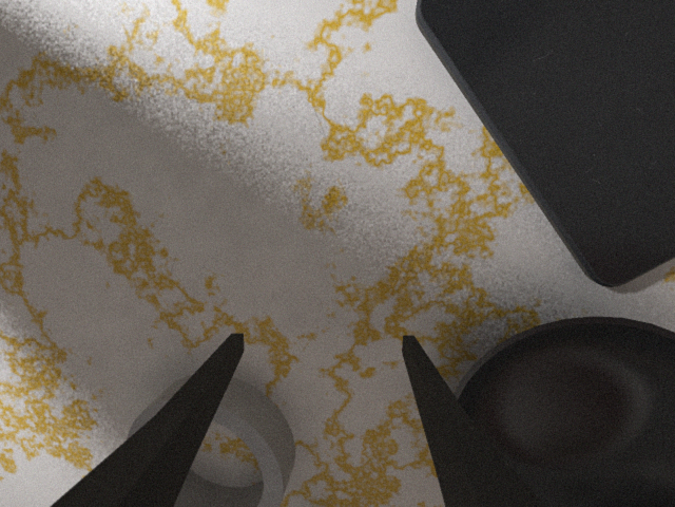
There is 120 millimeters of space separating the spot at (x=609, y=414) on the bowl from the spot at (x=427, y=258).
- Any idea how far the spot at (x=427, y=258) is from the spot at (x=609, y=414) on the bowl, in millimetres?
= 120
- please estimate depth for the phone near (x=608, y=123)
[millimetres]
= 132
